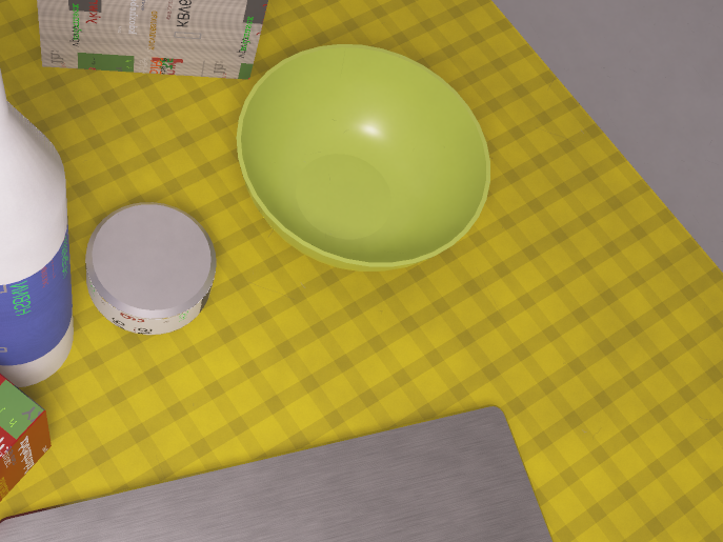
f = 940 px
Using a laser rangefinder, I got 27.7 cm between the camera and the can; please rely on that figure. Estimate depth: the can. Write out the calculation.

Depth = 27.7 cm (from the question)
So the depth is 27.7 cm.
